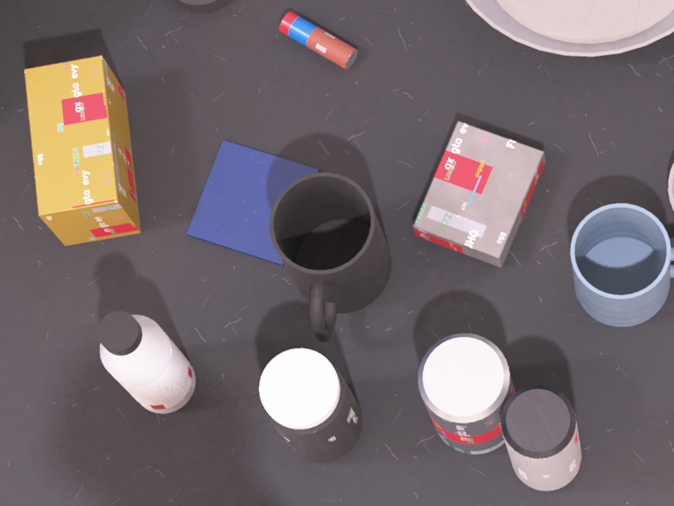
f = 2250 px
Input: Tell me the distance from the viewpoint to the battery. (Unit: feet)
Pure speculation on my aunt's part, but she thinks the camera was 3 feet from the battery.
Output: 5.9
